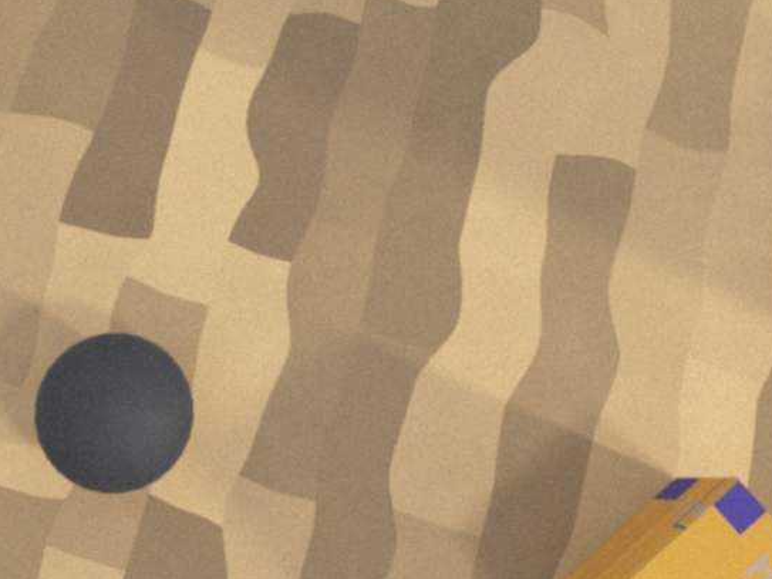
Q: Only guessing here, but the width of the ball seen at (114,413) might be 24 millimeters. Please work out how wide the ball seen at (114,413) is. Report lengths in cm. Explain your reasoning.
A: Depth: about 27.5 cm
Endpoints: (34, 413), (192, 413)
Apparent span = 192 - 34 = 158 px
Focal length: about 1140 px
Actual span = depth * apparent span / focal length = 27.5 * 158 / 1140 = 3.8 cm
